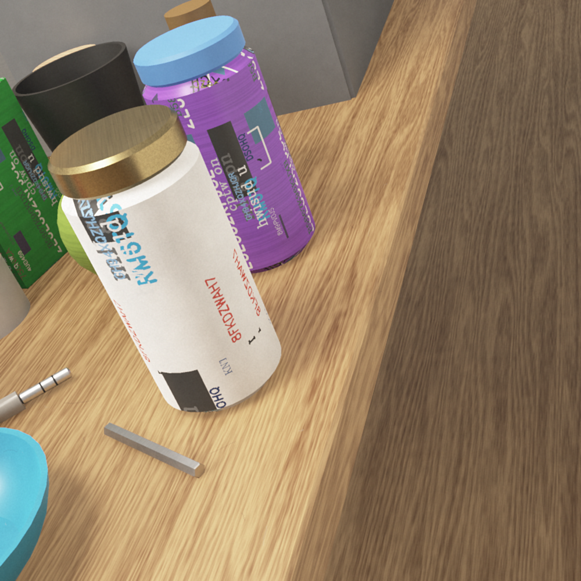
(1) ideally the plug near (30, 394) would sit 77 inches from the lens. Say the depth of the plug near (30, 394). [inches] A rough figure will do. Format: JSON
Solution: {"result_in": 18}
